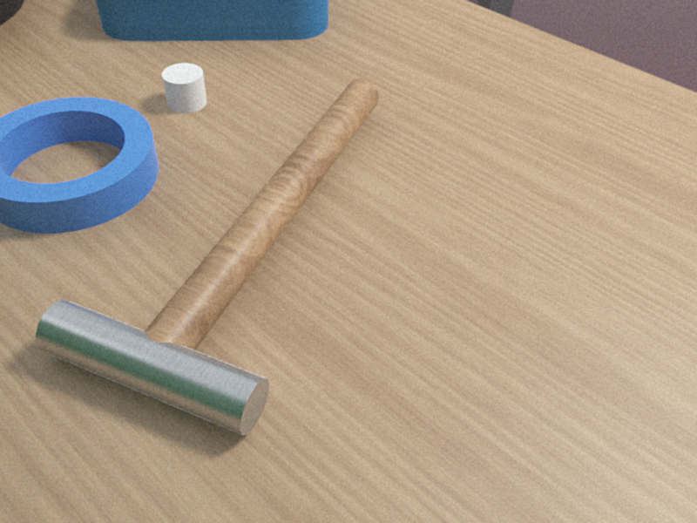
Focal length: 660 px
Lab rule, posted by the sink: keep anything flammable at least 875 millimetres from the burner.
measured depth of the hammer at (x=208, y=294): 327 millimetres
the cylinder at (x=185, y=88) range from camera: 465 millimetres
